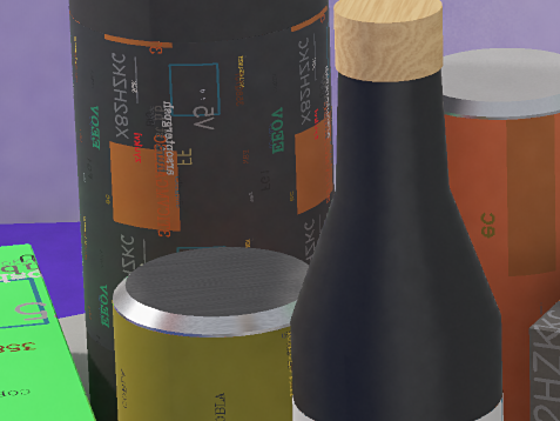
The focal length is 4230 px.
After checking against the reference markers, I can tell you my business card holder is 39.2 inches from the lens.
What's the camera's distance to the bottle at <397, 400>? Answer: That's 46.5 inches.
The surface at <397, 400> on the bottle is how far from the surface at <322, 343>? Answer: approx 1 inch
